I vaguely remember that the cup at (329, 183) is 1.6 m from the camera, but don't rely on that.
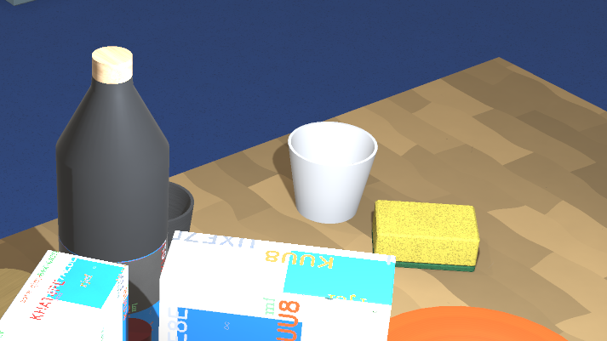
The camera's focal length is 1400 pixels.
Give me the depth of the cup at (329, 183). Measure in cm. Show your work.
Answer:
Real size: about 7.6 cm
Edges: (292, 172), (369, 172)
Size in pixels = 369 - 292 = 77 px
Depth = focal length * real size / size in pixels = 1400 * 7.6 / 77 = 138.2 cm
